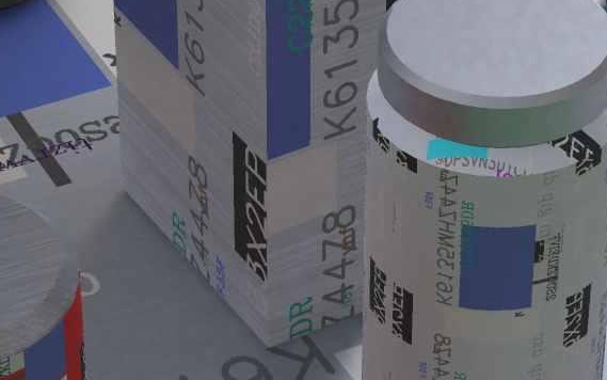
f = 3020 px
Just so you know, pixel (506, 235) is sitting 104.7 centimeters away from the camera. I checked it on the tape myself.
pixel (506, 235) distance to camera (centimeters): 104.7
